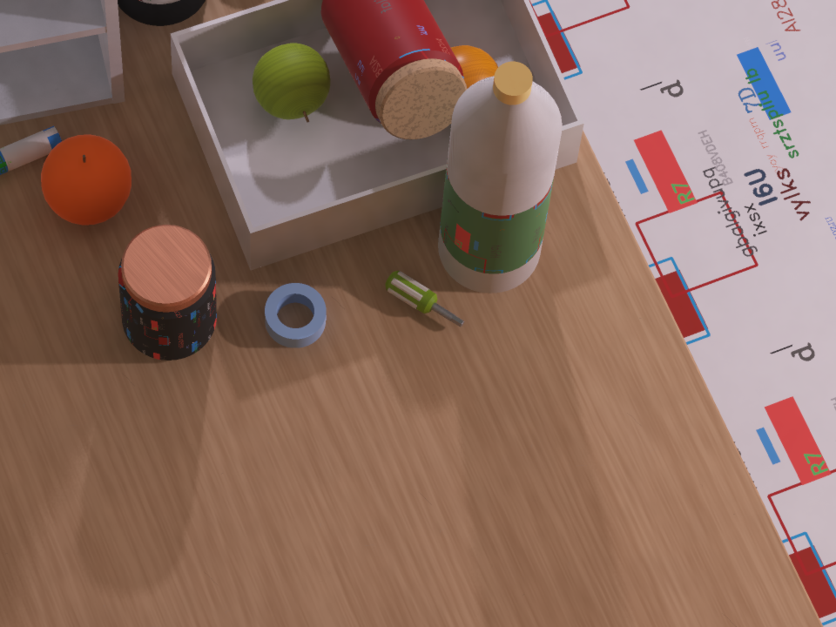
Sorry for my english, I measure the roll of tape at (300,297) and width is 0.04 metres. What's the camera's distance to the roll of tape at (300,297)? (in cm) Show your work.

Physical span = 4.0 cm (from the question)
Opposite edges: (265, 315), (325, 315)
Apparent span = 325 − 265 = 60 px
Focal length ≈ 3570 px
Depth = focal length × physical span ÷ apparent span = 3570 × 4.0 ÷ 60 = 238.0 cm
